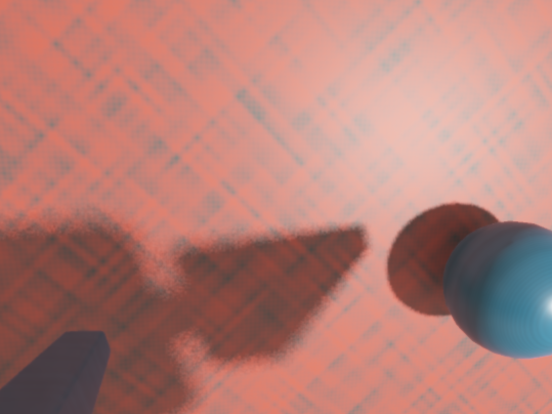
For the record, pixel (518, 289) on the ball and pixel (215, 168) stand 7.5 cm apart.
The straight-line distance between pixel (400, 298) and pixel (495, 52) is 7.1 cm.
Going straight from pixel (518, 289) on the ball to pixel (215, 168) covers 7.5 cm.
